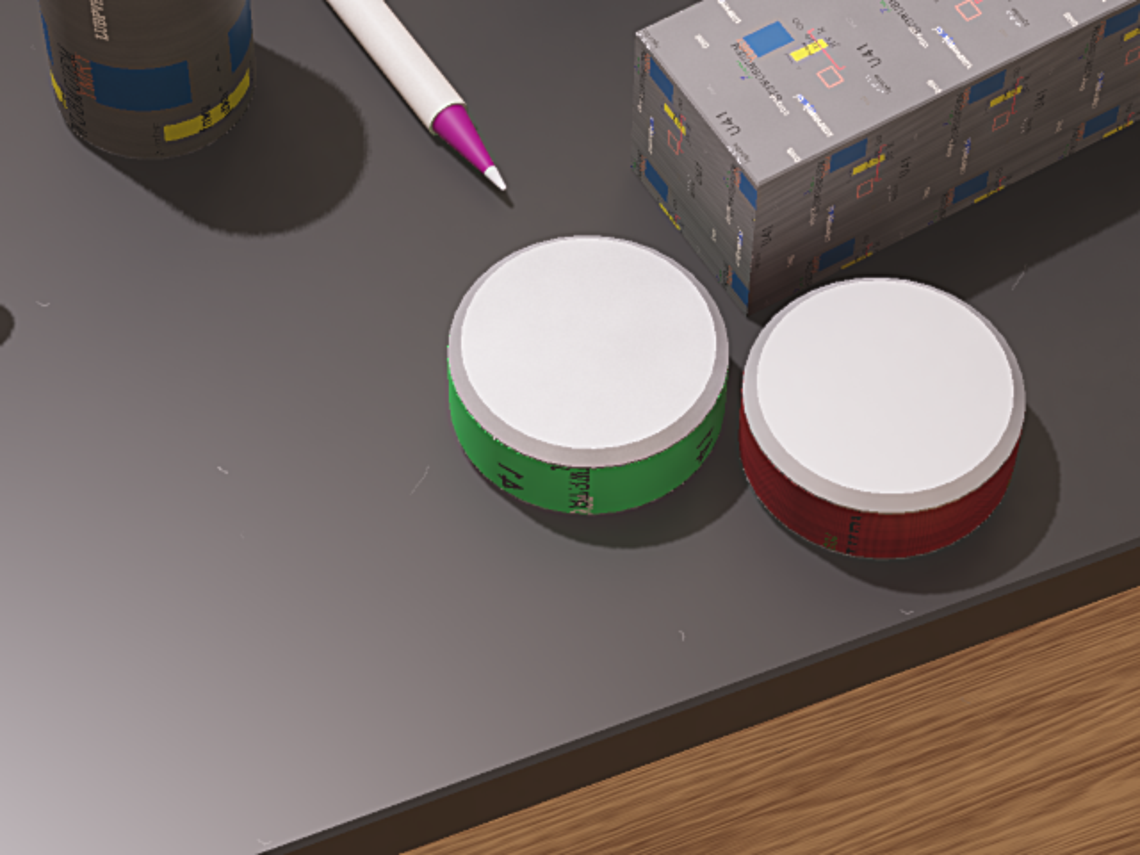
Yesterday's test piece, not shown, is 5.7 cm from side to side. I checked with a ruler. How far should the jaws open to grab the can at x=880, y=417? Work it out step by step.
Depth: about 113.0 cm
Edges: (742, 406), (1021, 431)
Apparent size = sqrt((1021 - 742)^2 + (431 - 406)^2) = 280 px
Focal length: about 3780 px
Physical size = depth * apparent size / focal length = 113.0 * 280 / 3780 = 8.4 cm
